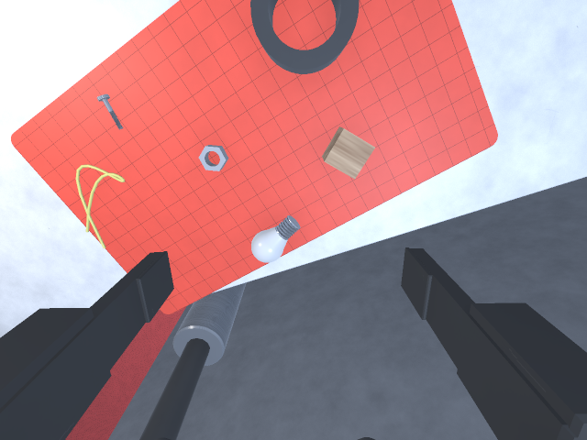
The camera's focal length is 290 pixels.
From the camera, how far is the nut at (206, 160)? 40.1 cm.
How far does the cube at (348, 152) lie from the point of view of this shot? 35.8 cm.
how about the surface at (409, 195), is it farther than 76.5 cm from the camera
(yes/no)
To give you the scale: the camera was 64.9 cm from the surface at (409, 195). No.
